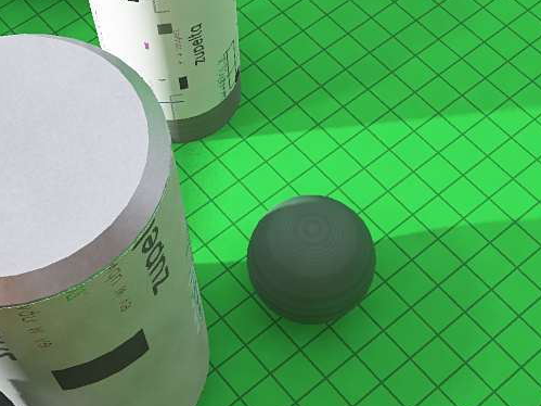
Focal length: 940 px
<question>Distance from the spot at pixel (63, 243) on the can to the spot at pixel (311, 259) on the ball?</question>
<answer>Approximately 10.5 centimetres.</answer>
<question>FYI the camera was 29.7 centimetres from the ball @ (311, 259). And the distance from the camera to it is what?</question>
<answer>You said it's 29.7 centimetres.</answer>
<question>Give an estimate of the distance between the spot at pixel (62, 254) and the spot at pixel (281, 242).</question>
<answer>It comes to 11.5 centimetres.</answer>
